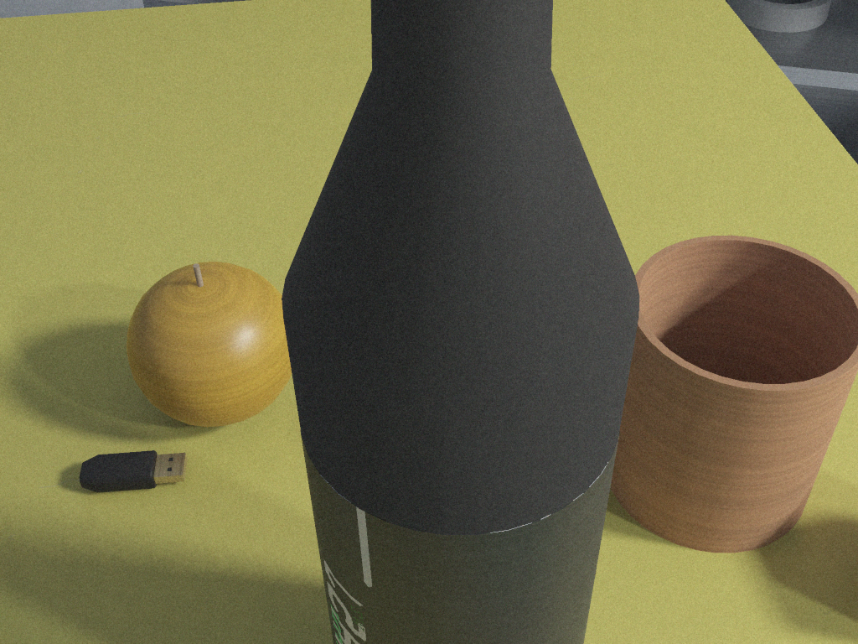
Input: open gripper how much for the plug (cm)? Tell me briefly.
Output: Maybe 1.6 centimeters.
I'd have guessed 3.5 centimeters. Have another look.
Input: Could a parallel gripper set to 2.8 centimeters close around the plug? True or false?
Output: True.
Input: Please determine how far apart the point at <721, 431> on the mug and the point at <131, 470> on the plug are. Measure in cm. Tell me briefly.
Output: I'd say 23 centimeters.
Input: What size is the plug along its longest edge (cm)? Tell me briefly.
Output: That's around 4.2 centimeters.
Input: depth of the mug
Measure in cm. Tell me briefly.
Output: Estimated at 33.7 centimeters.
